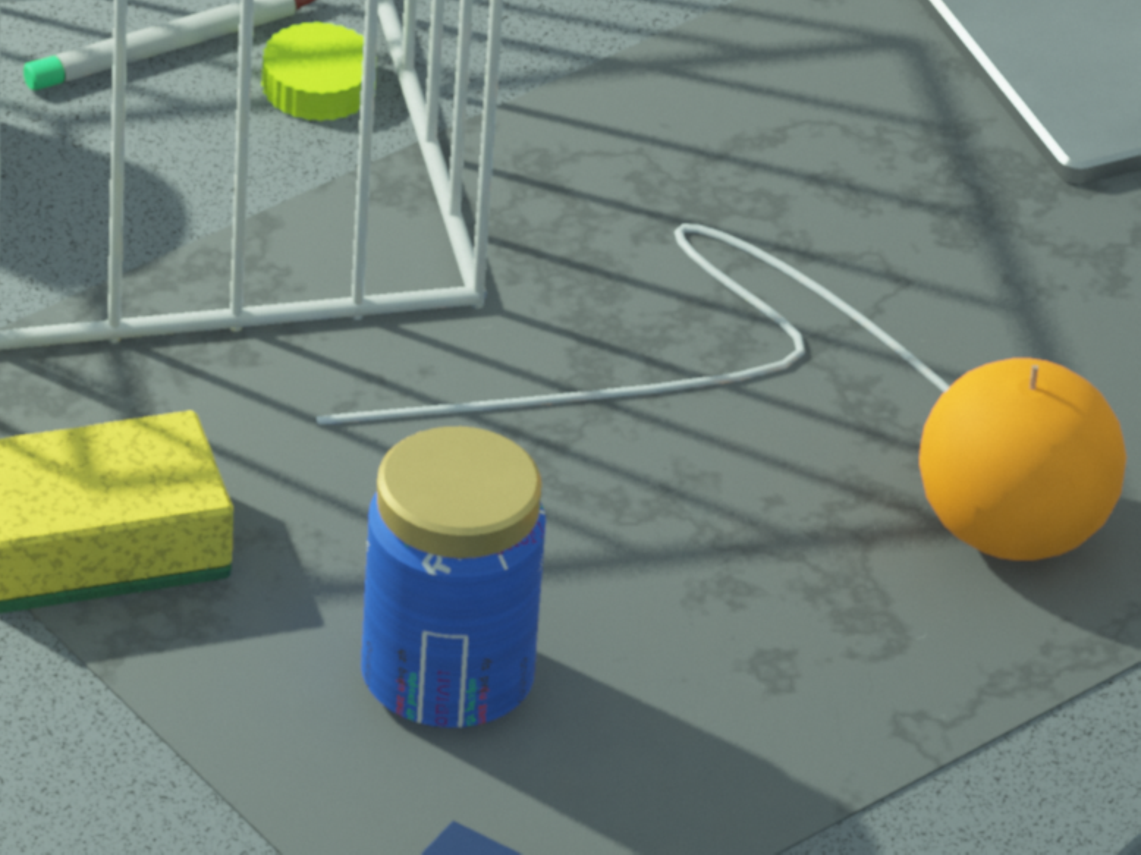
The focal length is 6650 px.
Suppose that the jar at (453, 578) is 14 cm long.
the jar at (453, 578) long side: 14 cm
